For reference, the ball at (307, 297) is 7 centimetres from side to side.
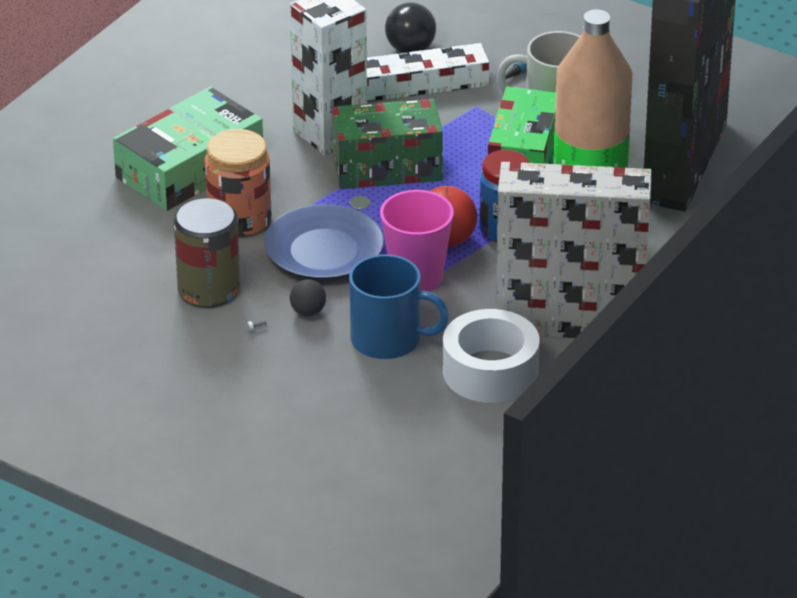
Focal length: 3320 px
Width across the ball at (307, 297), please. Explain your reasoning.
Actual size = 7.0 cm (from the question)
No estimate is needed, so the answer is 7.0 cm.
